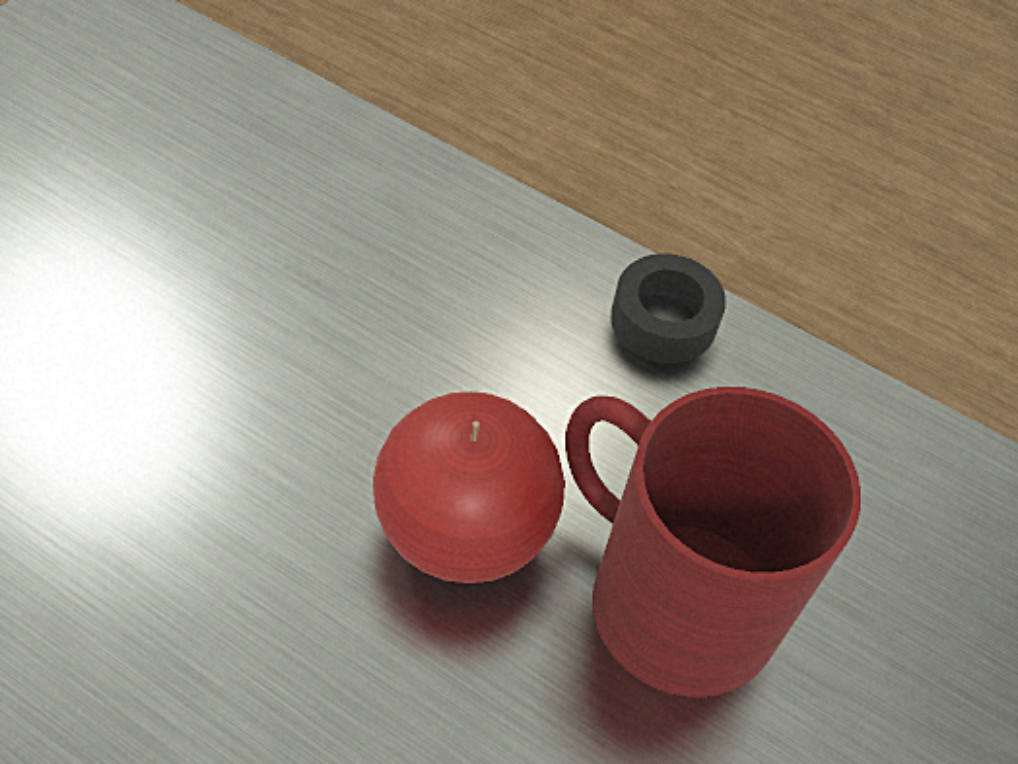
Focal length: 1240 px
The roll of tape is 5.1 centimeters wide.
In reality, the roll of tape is 5.1 centimeters wide.
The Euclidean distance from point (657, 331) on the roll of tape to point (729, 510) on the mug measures 10.2 centimeters.
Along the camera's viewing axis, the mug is 51.8 centimeters out.
